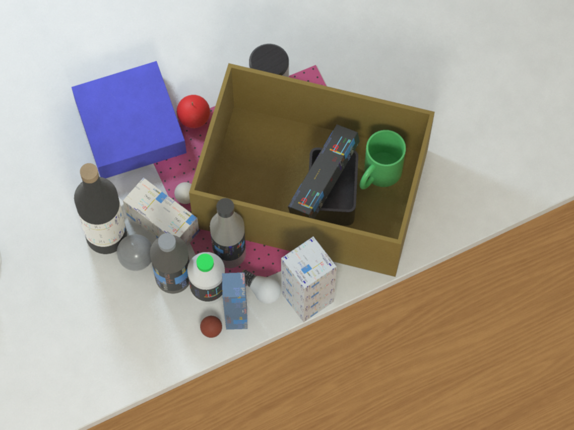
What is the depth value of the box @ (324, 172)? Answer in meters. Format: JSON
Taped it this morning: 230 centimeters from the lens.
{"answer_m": 2.3}

